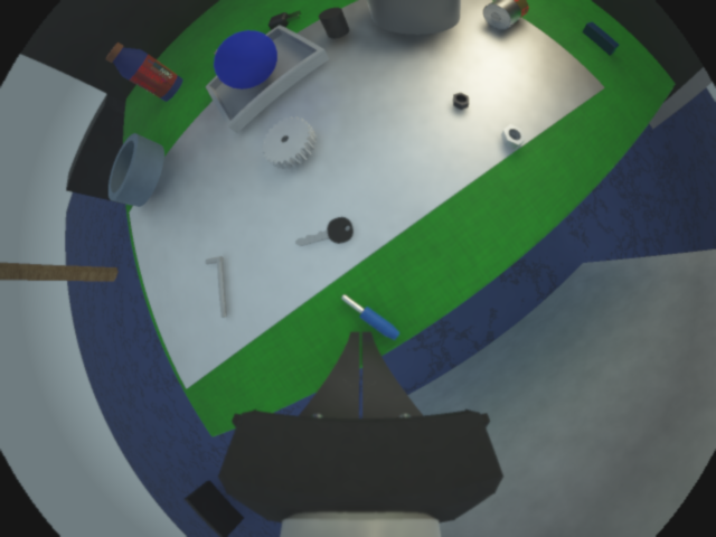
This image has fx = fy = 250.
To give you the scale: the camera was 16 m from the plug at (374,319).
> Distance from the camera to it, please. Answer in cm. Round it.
I think there's been a mix-up: it looks like 16 cm, not 16 m.
